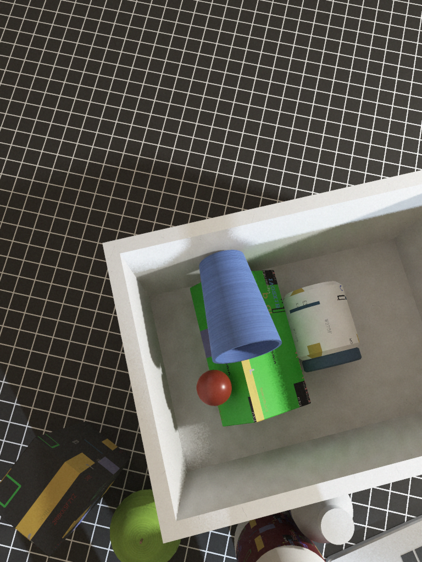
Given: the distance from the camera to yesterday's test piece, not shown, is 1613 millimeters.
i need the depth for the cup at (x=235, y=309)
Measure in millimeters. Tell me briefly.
The camera sees the cup at (x=235, y=309) at a depth of 462 millimeters.
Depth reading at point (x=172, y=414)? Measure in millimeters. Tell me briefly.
Relative to the camera, point (x=172, y=414) sits at a depth of 580 millimeters.
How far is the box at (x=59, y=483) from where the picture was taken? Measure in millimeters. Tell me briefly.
The box at (x=59, y=483) has a depth from the camera of 420 millimeters.
